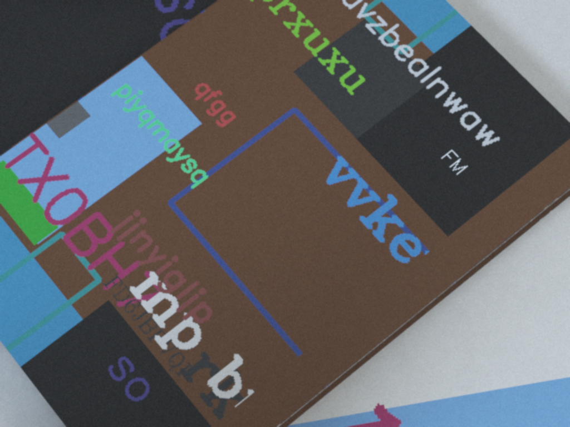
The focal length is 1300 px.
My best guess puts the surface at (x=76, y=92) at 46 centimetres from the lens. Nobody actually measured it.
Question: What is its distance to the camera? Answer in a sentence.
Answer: Relative to the camera, the surface at (x=76, y=92) sits at a depth of 45 centimetres.

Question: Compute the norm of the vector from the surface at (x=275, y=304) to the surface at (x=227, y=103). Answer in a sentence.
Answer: The vector from the surface at (x=275, y=304) to the surface at (x=227, y=103) has a length of 7.3 centimetres.

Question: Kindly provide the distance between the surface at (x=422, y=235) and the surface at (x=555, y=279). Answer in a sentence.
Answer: Measured in 3D, the distance from the surface at (x=422, y=235) to the surface at (x=555, y=279) is 4.6 centimetres.

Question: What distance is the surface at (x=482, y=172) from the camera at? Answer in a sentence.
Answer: The camera sees the surface at (x=482, y=172) at a depth of 42.4 centimetres.

